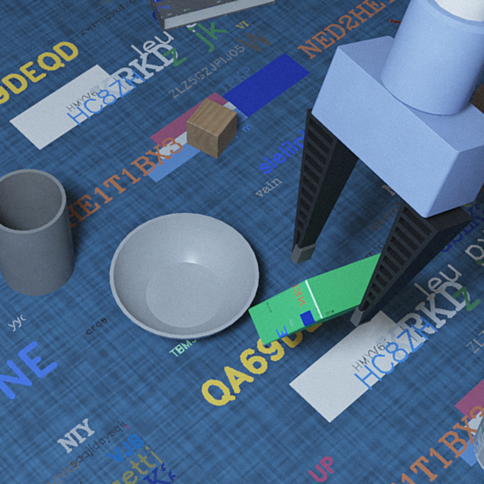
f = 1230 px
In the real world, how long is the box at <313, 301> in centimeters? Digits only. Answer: 9.3
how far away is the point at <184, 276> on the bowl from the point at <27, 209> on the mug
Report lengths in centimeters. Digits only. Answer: 14.6
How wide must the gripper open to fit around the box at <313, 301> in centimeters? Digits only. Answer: 3.2
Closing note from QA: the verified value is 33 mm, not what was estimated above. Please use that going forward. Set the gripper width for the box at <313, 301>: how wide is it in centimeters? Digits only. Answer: 3.3
